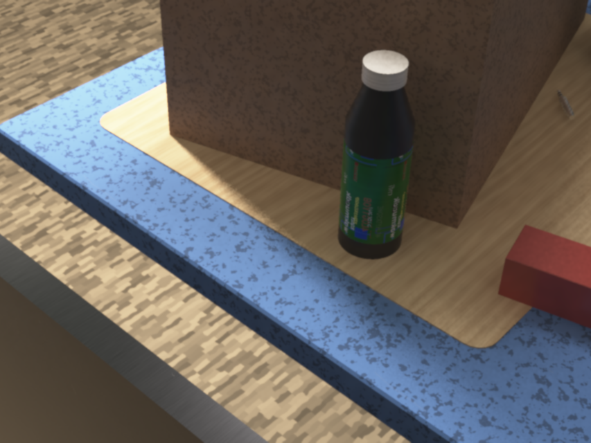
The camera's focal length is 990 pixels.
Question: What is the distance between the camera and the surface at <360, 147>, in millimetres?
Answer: The surface at <360, 147> sits about 673mm away.

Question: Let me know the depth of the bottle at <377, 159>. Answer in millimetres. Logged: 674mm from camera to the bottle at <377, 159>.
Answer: It's 674mm away.

